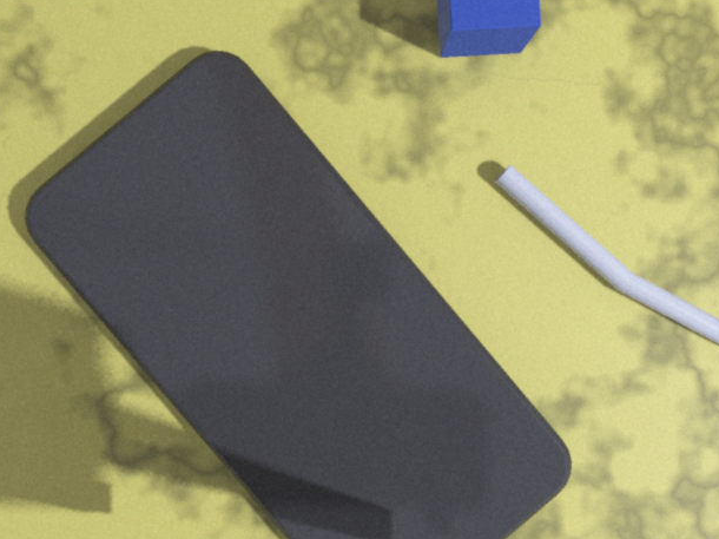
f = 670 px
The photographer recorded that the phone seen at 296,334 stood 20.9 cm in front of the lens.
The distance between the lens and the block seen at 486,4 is 19.3 cm.
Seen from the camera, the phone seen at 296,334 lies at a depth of 20.9 cm.
